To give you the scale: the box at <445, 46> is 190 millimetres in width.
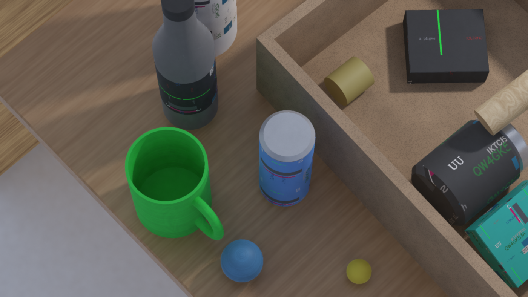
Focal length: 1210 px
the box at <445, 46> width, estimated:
190 millimetres
